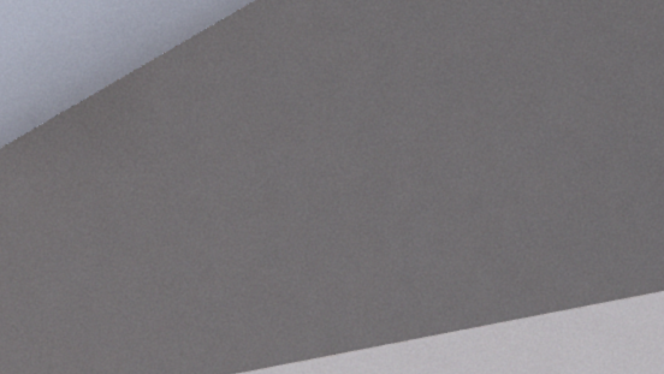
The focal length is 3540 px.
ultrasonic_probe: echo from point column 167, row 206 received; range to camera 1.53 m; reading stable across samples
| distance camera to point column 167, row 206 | 1.53 m |
